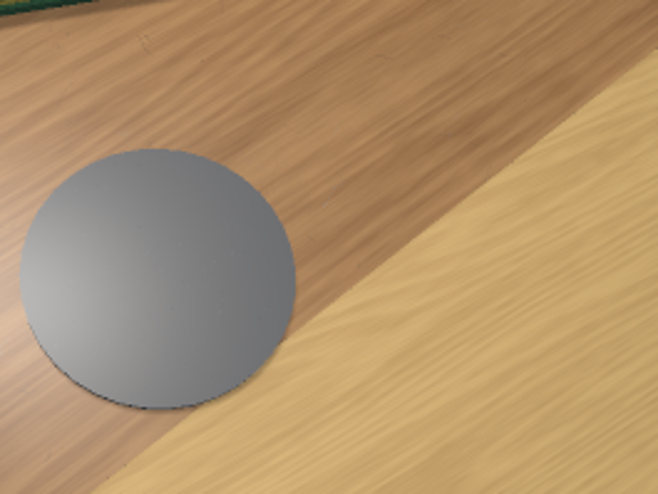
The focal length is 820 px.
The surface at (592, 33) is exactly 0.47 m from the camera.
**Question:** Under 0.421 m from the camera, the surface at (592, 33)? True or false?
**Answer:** false

